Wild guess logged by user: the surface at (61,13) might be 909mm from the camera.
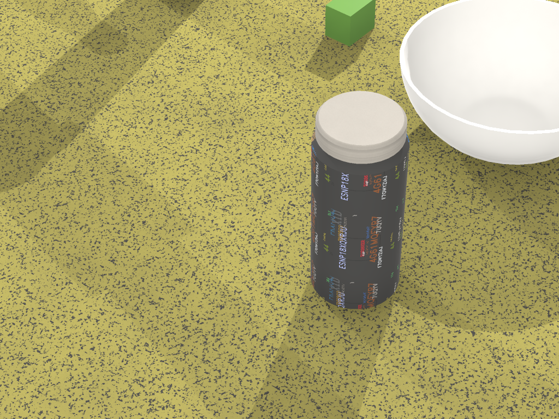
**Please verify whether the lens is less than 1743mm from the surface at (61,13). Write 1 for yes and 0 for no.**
1

